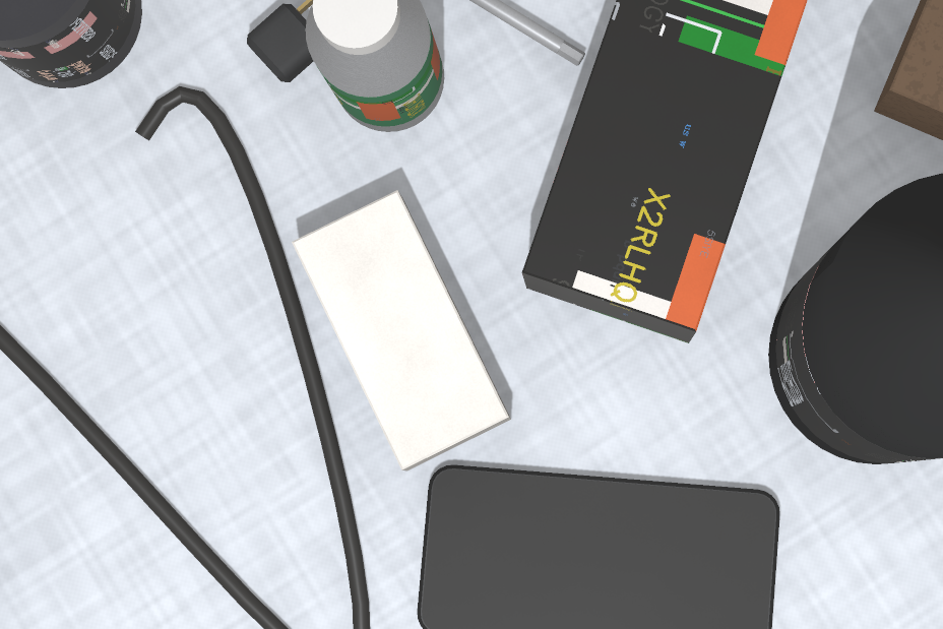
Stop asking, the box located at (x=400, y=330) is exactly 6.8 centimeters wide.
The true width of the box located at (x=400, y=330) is 6.8 centimeters.
